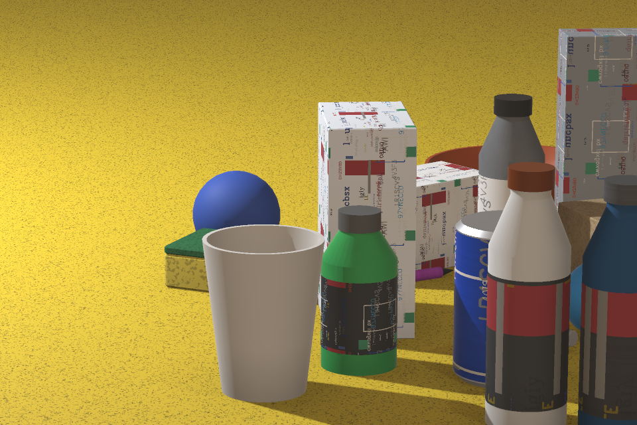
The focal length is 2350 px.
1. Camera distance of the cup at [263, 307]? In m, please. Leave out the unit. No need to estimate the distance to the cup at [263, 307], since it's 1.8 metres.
1.8
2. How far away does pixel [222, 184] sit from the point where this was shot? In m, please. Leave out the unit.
2.22
